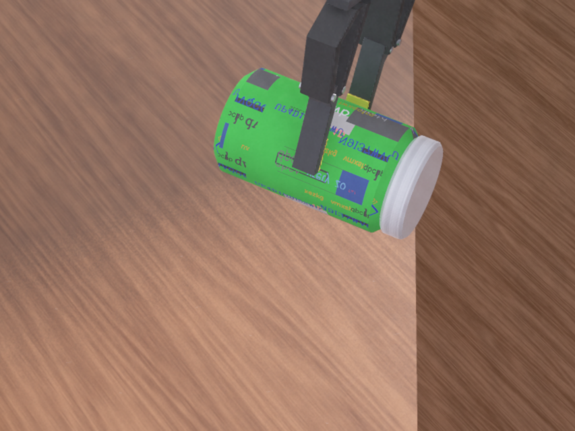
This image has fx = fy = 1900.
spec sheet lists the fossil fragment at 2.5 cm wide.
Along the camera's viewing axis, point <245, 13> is 293.6 cm out.
